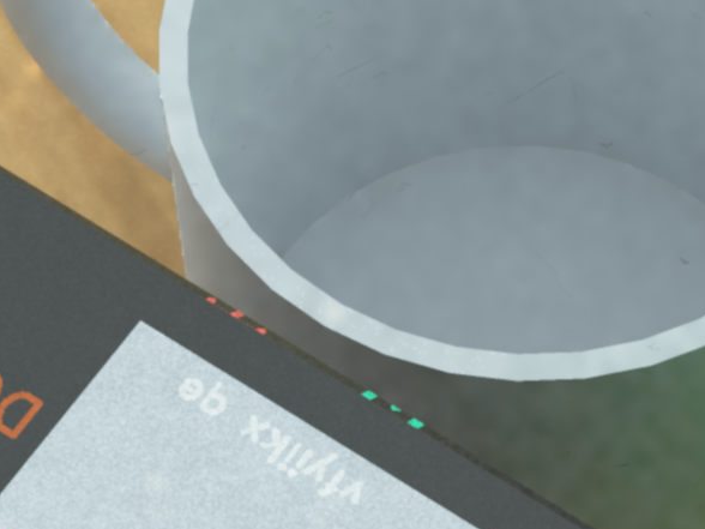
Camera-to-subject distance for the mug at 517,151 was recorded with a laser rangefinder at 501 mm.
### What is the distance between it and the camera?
501 mm.

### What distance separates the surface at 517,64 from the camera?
483 mm.

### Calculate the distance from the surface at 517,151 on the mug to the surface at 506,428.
104 mm.

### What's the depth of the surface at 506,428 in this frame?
402 mm.

